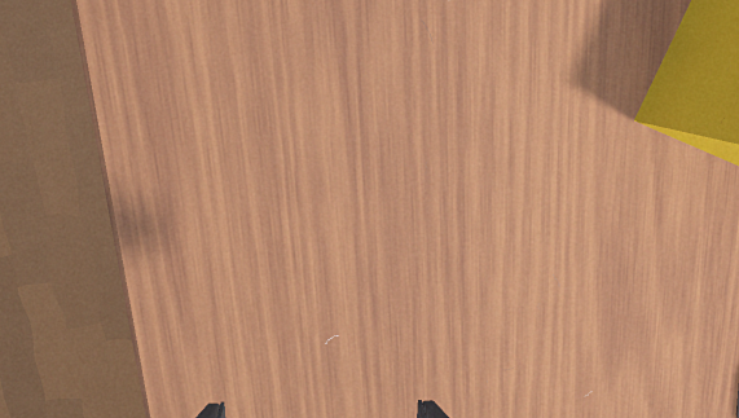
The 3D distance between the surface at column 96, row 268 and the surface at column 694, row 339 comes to 28.8 inches.
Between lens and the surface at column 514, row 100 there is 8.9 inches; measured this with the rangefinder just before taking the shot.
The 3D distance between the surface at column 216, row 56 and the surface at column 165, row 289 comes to 3.1 inches.
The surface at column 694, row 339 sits 10.6 inches from the camera.
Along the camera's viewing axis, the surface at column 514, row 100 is 8.9 inches out.
